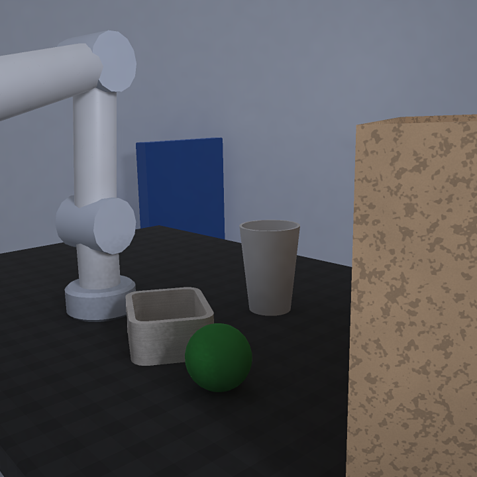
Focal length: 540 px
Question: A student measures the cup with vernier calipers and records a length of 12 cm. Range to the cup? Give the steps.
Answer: True span ≈ 12.0 cm (from the question)
Edges: (269, 220), (269, 315)
Span in the image = 315 − 220 = 95 px
Depth = focal length × true span ÷ span in the image = 540 × 12.0 ÷ 95 = 68.2 cm
